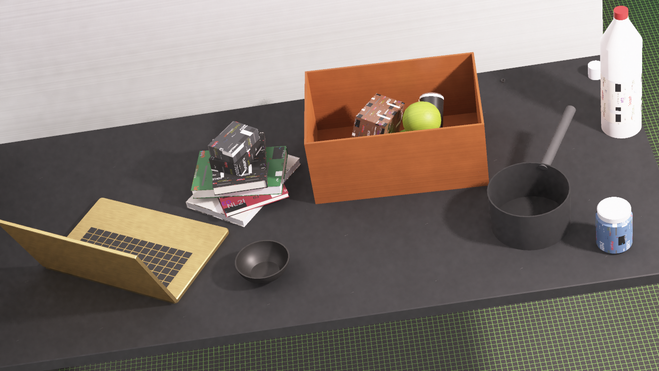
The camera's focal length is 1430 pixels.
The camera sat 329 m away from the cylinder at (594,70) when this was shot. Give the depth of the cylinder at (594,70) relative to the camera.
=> That 329 m doesn't fit this picture. I'd estimate 329 centimetres.
